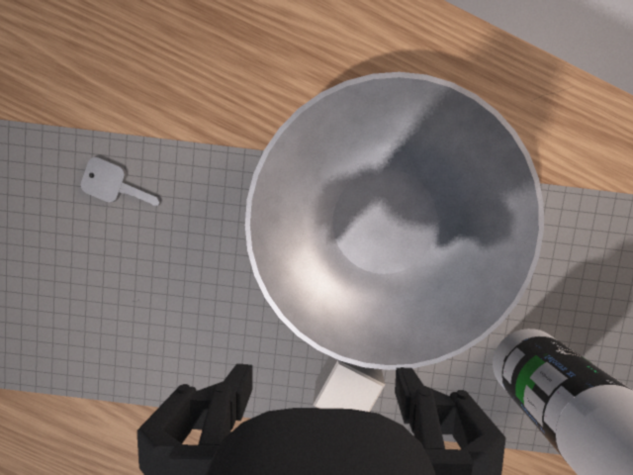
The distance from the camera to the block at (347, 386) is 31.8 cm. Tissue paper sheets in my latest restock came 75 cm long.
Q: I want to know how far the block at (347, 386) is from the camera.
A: Using the given value, 31.8 cm.
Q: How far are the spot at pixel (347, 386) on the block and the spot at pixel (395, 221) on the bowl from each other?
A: It comes to 15.1 cm.
